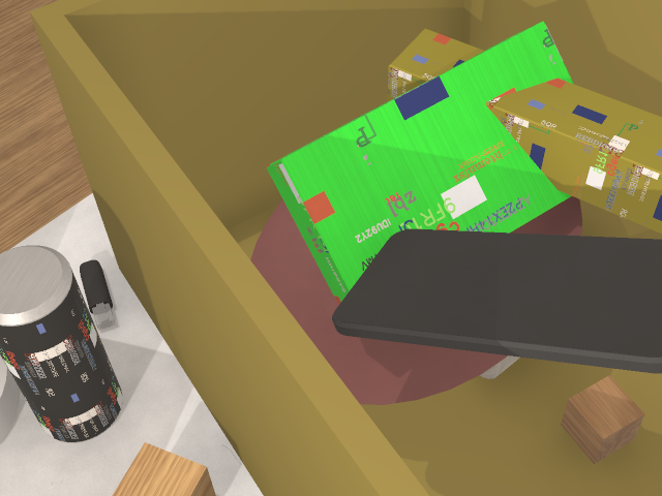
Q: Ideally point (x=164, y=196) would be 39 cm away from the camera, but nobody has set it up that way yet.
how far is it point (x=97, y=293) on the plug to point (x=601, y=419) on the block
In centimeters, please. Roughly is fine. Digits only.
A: 33
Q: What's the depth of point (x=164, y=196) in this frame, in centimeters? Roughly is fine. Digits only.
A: 41
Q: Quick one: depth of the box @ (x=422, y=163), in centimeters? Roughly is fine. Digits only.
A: 49
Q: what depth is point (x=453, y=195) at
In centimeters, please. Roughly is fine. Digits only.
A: 49
